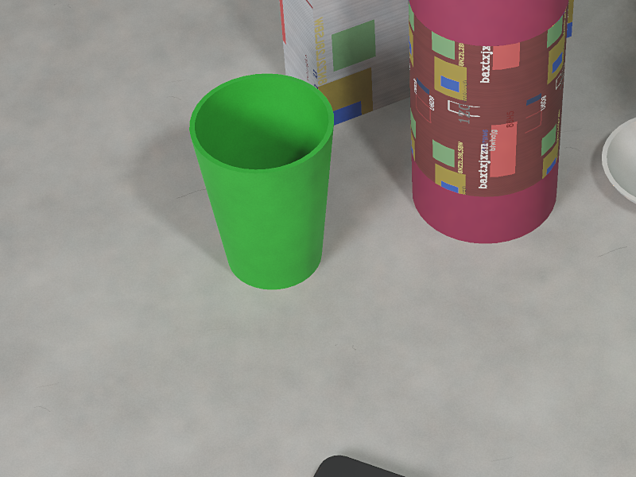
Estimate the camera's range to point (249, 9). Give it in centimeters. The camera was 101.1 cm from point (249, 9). 101.1
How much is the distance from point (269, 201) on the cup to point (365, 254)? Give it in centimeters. 8.3
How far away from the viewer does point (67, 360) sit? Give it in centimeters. 84.8
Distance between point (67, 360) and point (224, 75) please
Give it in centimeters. 20.1
